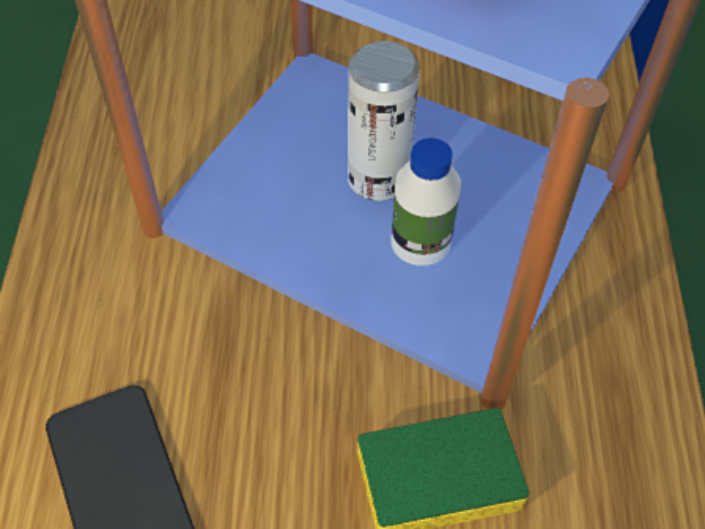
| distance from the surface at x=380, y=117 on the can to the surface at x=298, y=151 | 137 mm |
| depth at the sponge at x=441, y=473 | 625 mm |
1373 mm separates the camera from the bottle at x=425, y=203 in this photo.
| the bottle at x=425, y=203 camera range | 1373 mm |
